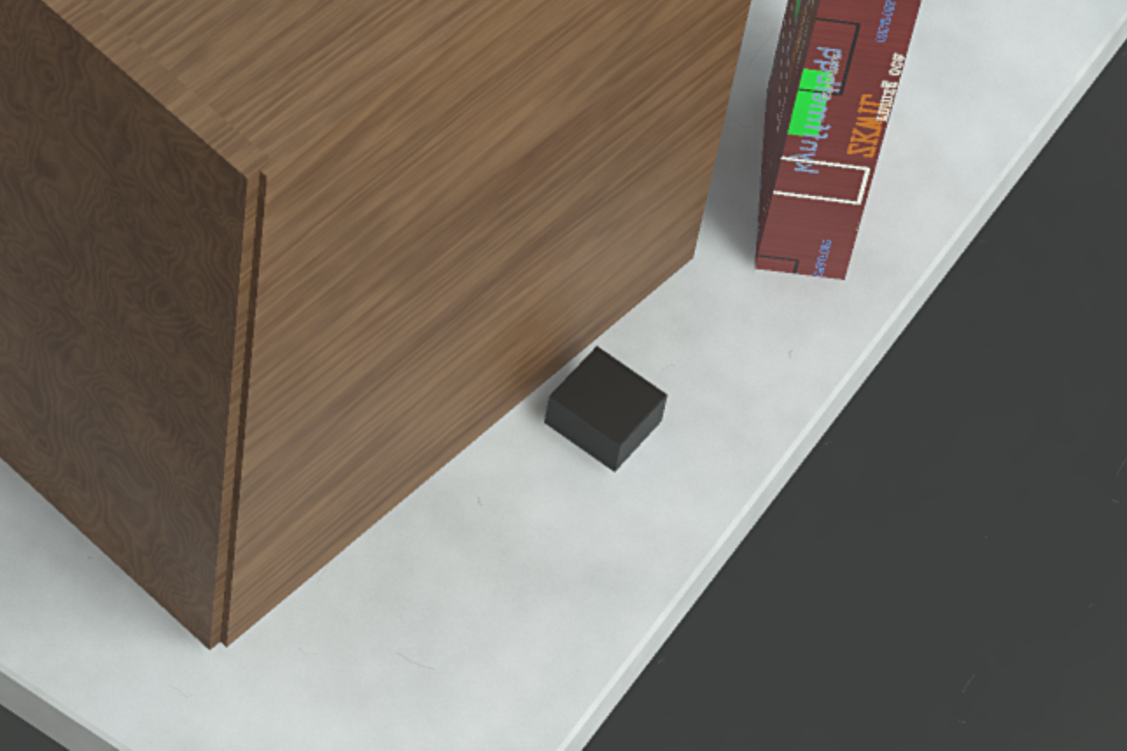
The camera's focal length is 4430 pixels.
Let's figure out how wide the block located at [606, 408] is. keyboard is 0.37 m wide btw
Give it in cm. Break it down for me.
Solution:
Distance ≈ 177.4 cm
Endpoints: (565, 380), (645, 436)
Apparent size = √((645 - 565)² + (436 - 380)²) = 98 px
Actual size = distance · apparent size / focal length = 177.4 · 98 / 4430 = 3.9 cm
